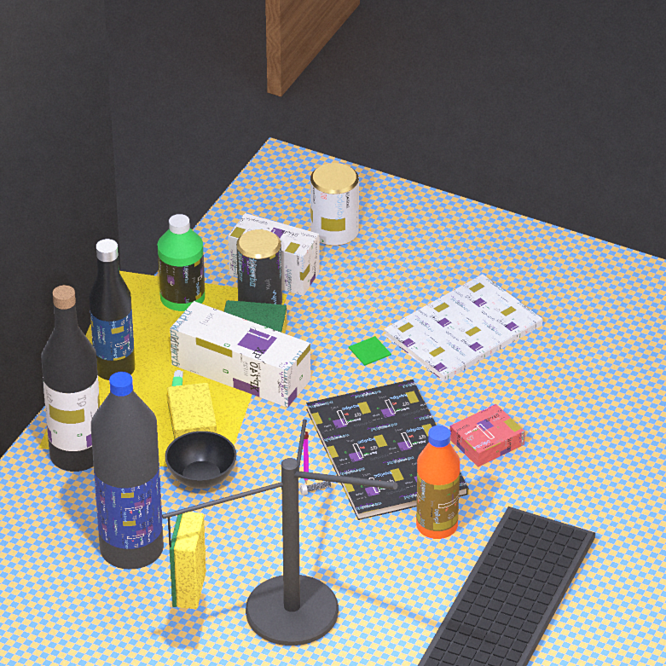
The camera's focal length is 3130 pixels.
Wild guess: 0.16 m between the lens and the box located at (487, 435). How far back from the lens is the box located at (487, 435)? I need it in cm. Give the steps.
True span ≈ 8.8 cm
Edge pixels: (460, 448), (514, 421)
Span in pixels = √((514 − 460)² + (448 − 421)²) = 60 px
Depth = focal length × true span ÷ span in pixels = 3130 × 8.8 ÷ 60 = 459.1 cm
